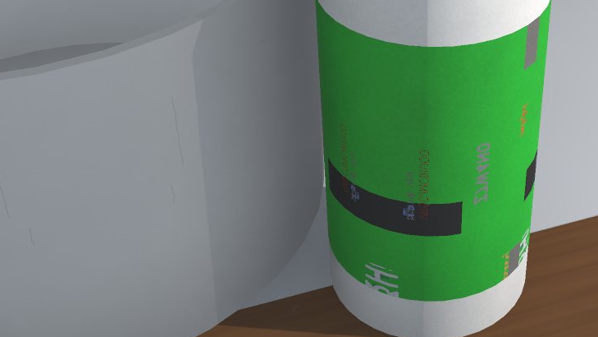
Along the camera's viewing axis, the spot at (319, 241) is 12.6 inches out.
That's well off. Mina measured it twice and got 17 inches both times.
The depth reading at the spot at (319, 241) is 17 inches.
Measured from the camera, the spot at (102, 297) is 14.3 inches away.
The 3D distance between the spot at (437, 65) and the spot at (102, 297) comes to 5.4 inches.
